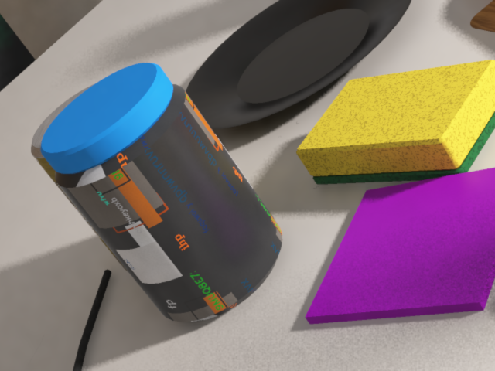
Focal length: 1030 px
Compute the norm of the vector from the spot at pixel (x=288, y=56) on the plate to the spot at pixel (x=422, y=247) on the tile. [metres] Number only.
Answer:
0.321
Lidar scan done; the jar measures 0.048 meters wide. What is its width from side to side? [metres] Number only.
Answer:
0.048
